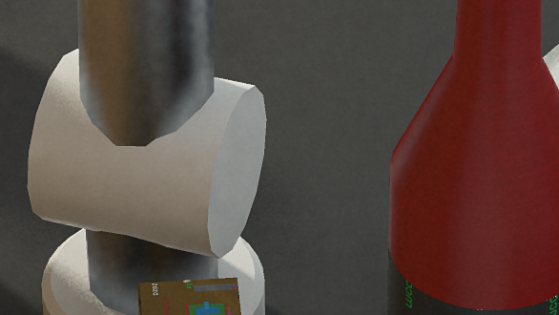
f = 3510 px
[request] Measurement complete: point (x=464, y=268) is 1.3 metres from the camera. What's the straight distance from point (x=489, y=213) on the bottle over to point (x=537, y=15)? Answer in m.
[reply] 0.08
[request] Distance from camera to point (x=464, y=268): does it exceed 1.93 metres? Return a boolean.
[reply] False
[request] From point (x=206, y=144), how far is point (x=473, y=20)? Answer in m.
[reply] 0.2
